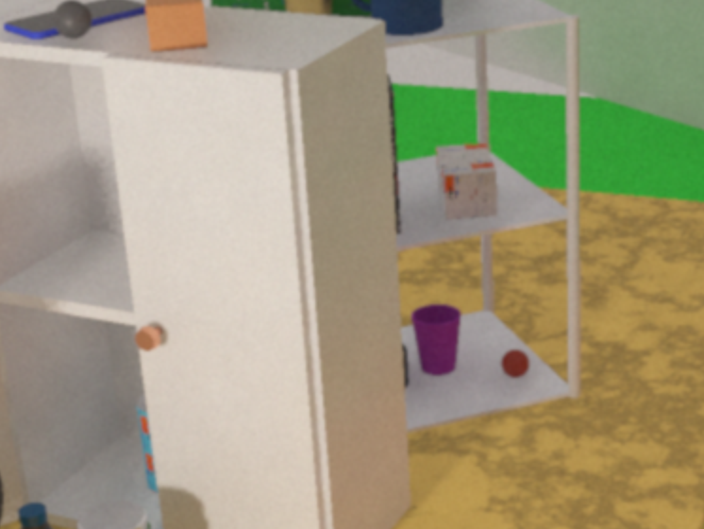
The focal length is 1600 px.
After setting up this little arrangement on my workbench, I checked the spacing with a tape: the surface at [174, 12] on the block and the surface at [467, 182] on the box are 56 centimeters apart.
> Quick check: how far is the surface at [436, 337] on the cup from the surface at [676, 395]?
I get 34 centimeters.
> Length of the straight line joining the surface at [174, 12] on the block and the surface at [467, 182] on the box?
You said it's 56 centimeters.
